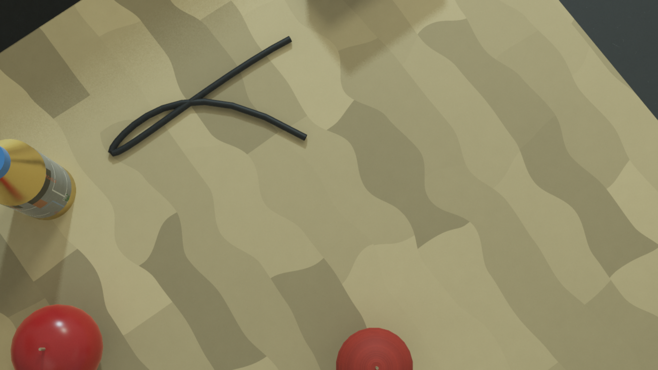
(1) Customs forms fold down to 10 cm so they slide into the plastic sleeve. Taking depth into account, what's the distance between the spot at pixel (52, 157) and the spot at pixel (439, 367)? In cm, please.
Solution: 43.1 centimetres or so.
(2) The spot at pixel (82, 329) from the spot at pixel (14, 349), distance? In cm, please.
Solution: About 6 centimetres, straight-line.
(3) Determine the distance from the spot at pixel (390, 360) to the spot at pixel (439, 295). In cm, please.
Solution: Somewhere around 10.2 centimetres.
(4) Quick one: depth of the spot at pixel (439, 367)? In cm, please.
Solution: Roughly 77 centimetres.
